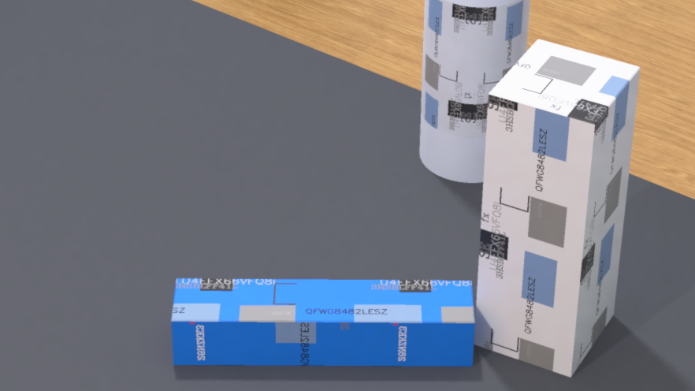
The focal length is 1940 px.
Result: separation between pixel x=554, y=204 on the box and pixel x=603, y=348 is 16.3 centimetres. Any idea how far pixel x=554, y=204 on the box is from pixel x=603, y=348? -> 16.3 centimetres.
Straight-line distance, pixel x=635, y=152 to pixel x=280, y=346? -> ~172.9 centimetres.
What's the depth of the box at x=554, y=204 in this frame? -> ~138.8 centimetres.
